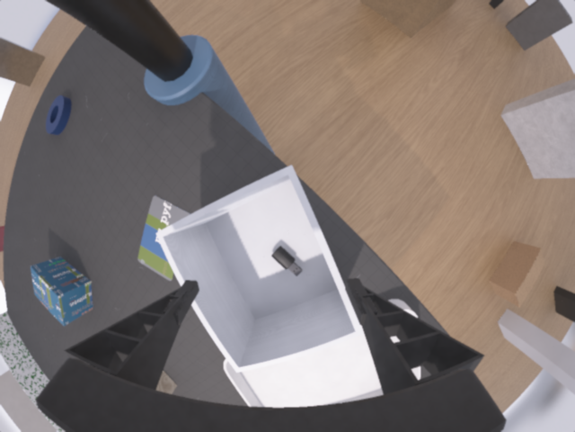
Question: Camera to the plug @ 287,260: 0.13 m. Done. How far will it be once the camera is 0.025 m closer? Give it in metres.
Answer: 0.105 m

